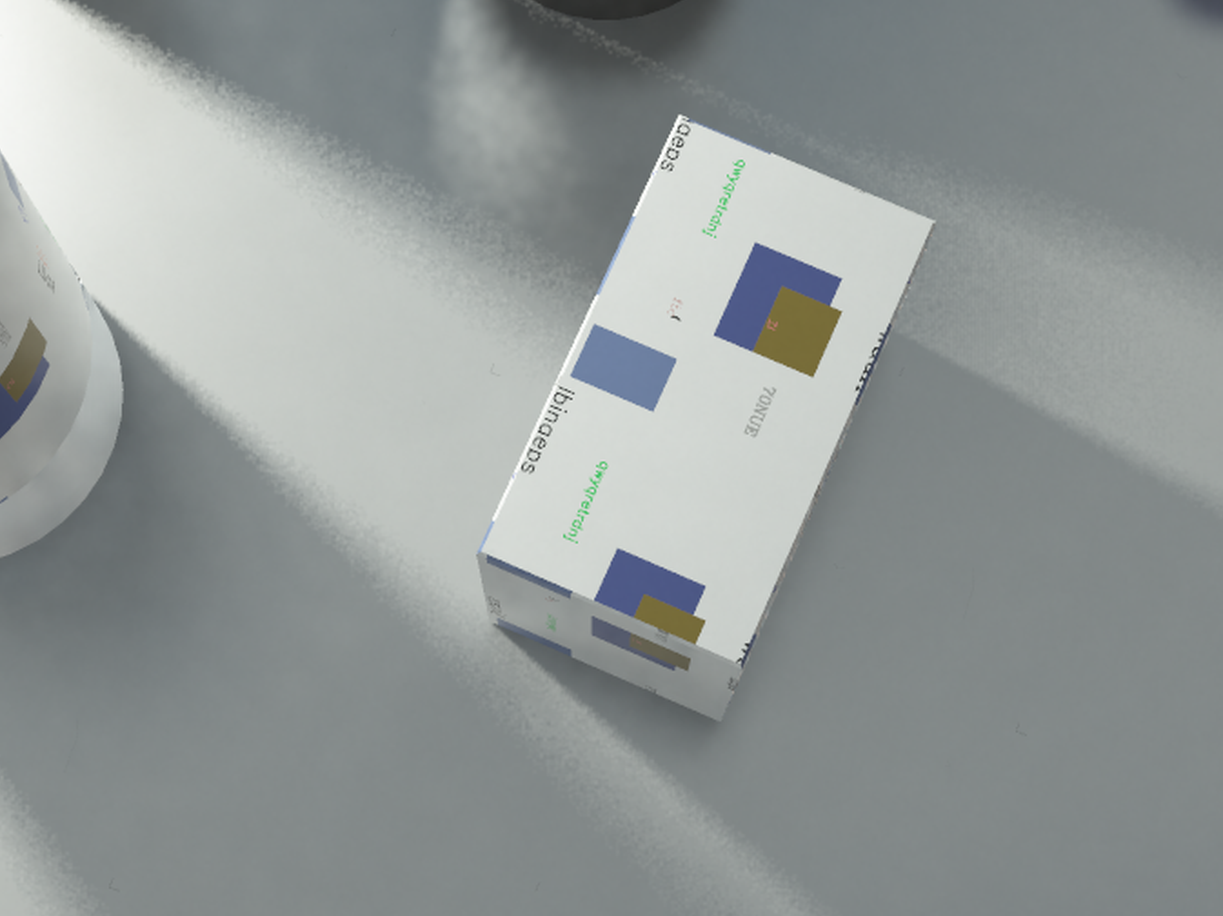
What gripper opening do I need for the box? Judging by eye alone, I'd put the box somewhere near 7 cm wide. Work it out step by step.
Distance from the camera ≈ 53.1 cm
Edge pixels: (568, 358), (829, 472)
Apparent span = √((829 - 568)² + (472 - 358)²) = 285 px
Focal length ≈ 2400 px
Real span = distance from the camera × apparent span / focal length = 53.1 × 285 / 2400 = 6.3 cm
